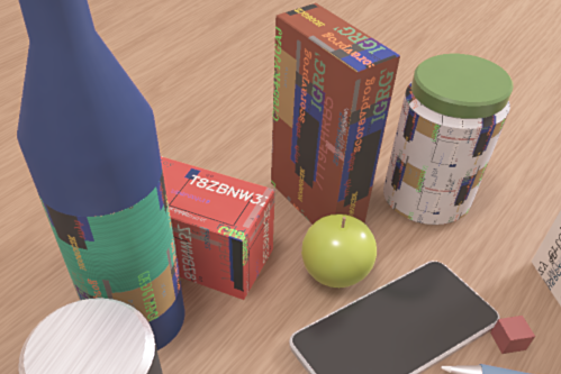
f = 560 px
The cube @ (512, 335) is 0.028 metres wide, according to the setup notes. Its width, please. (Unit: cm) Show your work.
Real size = 2.8 cm (as stated)
No estimate is needed, so the answer is 2.8 cm.
